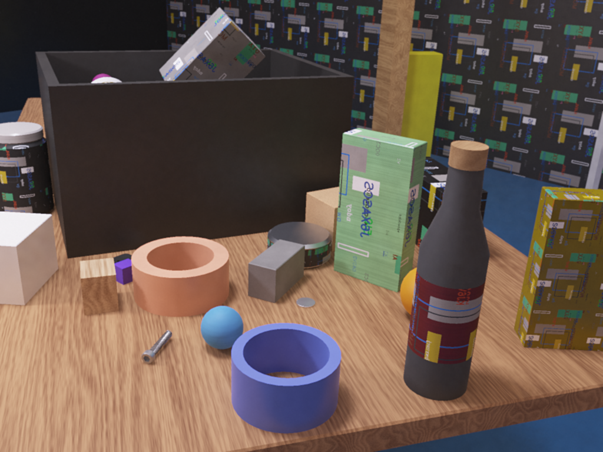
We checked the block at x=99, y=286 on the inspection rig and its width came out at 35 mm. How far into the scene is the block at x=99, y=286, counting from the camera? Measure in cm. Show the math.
Real size ≈ 3.5 cm (as stated)
Endpoints: (82, 288), (116, 284)
Size in pixels = √((116 - 82)² + (288 - 284)²) = 34 px
Focal length ≈ 630 px
Distance = focal length · real size / size in pixels = 630 · 3.5 / 34 = 64.9 cm
